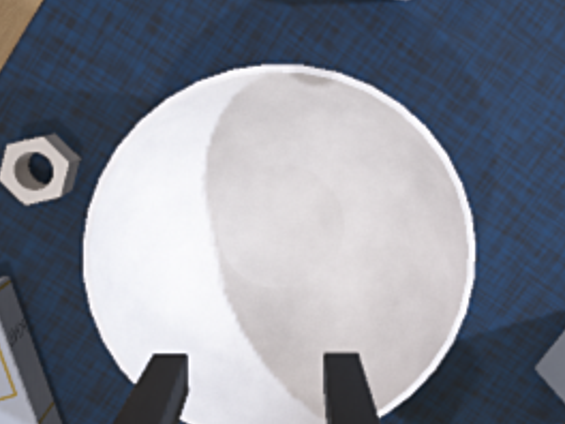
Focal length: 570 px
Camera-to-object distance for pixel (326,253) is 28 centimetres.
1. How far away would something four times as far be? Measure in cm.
112 centimetres
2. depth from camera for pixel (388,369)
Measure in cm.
roughly 25.1 centimetres
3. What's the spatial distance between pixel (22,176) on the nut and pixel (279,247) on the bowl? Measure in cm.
roughly 12.4 centimetres
